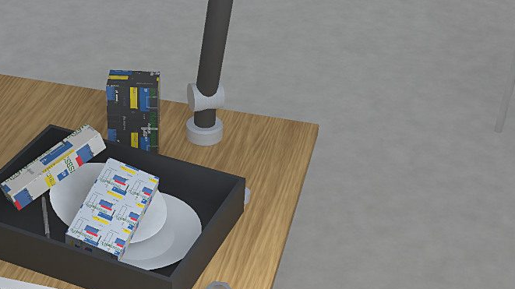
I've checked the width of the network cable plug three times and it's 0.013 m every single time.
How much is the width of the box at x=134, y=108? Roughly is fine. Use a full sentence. Edge to edge, the box at x=134, y=108 spans 0.1 m.
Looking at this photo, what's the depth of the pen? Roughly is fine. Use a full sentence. In camera coordinates, the pen has a depth of 1.6 m.
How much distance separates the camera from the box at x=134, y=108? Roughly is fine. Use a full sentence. In camera coordinates, the box at x=134, y=108 has a depth of 1.7 m.
